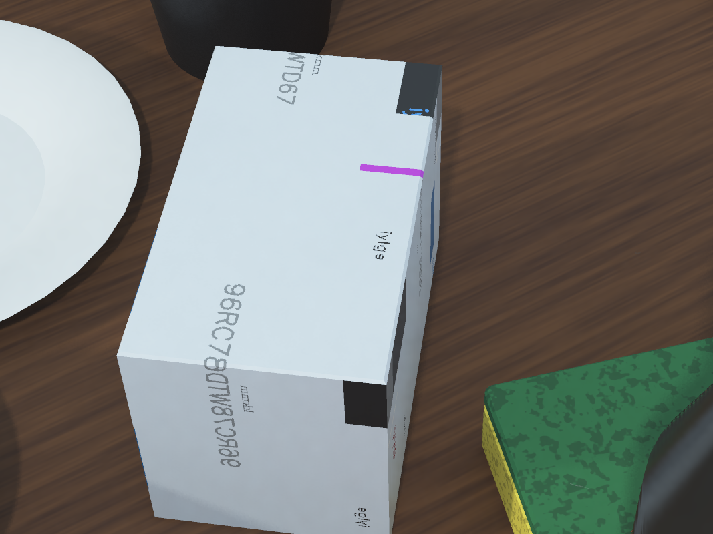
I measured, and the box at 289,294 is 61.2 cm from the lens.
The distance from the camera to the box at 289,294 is 61.2 cm.
